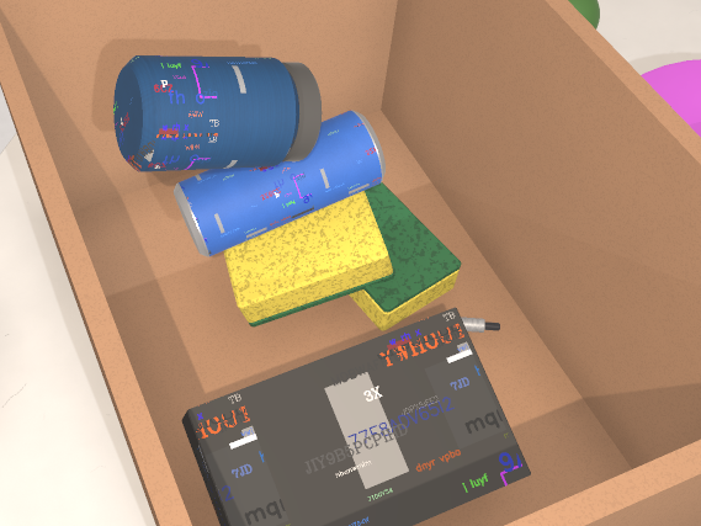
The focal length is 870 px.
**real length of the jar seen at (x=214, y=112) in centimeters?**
approx. 12.1cm

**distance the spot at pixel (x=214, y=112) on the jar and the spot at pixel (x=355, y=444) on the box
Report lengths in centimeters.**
approx. 19.9cm

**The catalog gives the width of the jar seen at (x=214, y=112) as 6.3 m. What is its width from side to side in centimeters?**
It looks closer to 6.3cm, so I'd double-check that 6.3 m.

